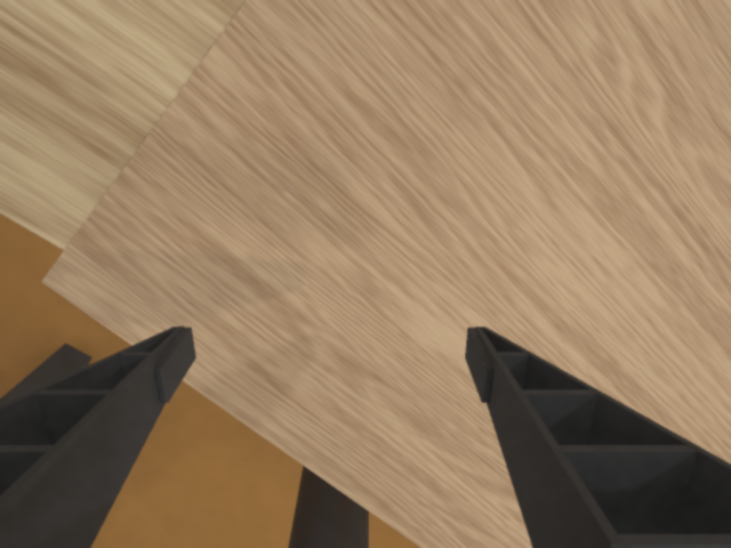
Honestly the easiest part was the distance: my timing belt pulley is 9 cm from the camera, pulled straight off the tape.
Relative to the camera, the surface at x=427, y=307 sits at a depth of 20 cm.
